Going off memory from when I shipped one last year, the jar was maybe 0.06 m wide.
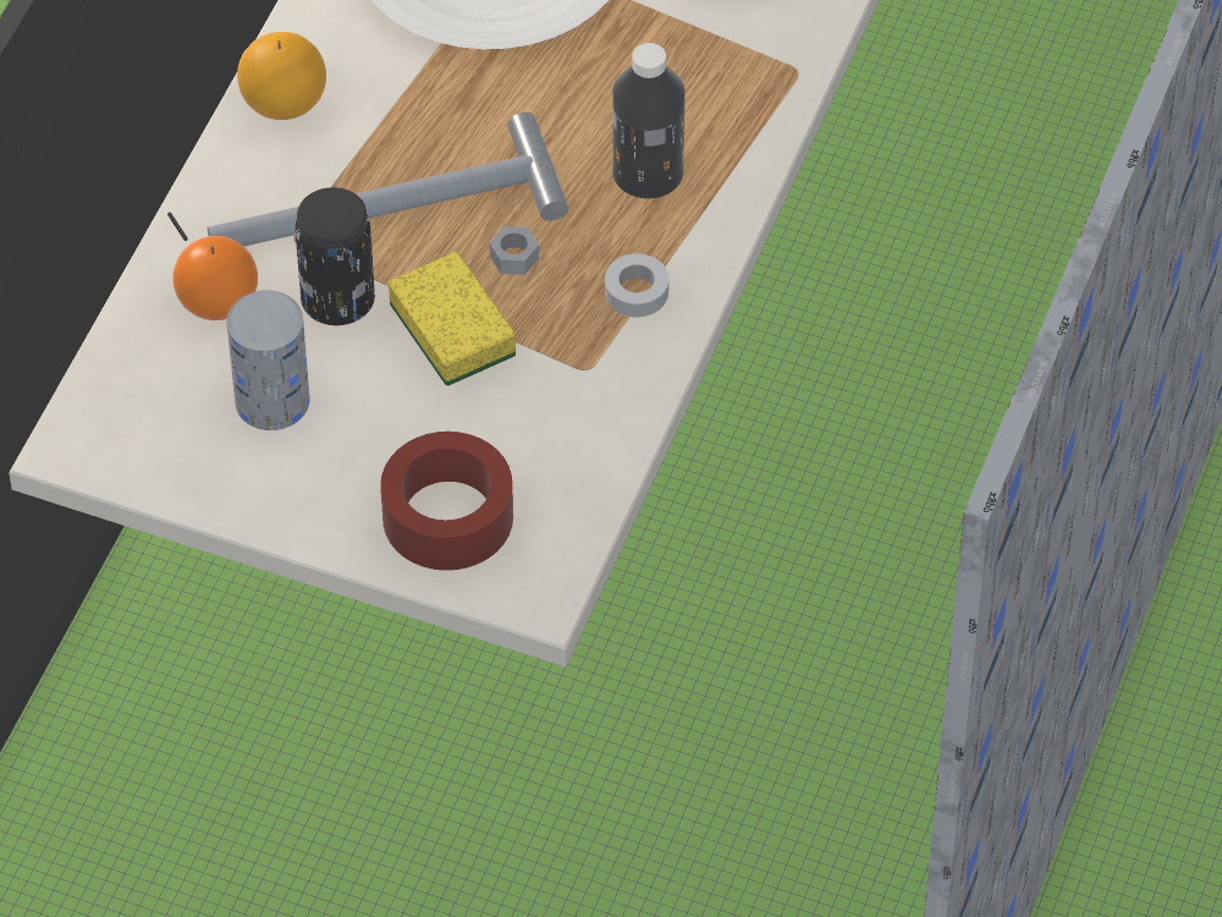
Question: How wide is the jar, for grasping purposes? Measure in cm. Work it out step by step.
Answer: Distance from the camera ≈ 418.1 cm
Edges: (297, 259), (371, 253)
Size in the image = sqrt((371 - 297)^2 + (259 - 253)^2) = 74 px
Focal length ≈ 4770 px
Real size = distance from the camera * size in the image / focal length = 418.1 * 74 / 4770 = 6.5 cm
